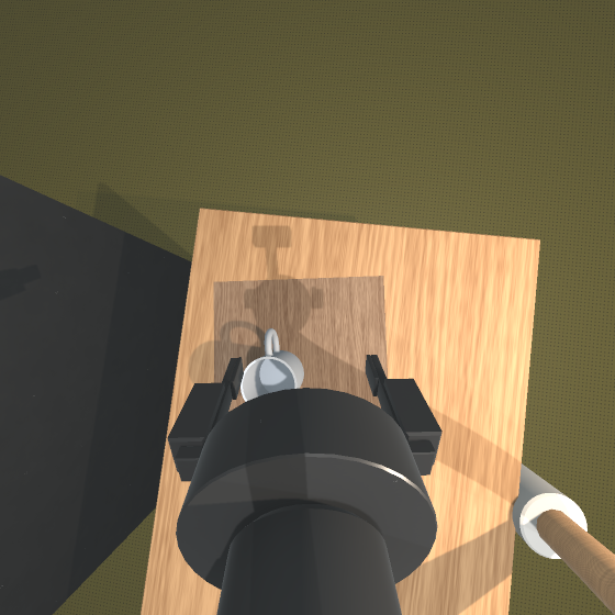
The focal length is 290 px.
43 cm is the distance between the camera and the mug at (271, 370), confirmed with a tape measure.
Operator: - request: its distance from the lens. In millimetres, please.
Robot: 430
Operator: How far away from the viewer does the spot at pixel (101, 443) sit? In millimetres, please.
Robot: 730
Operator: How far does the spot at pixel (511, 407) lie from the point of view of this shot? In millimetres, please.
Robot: 404
